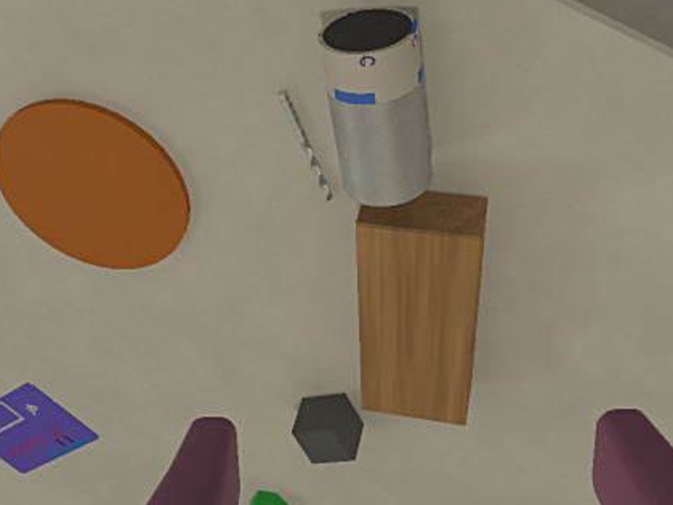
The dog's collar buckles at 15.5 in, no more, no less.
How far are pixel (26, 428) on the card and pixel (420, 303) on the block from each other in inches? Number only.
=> 11.5
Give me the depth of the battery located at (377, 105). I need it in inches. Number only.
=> 11.5
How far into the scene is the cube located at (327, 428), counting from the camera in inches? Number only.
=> 16.9
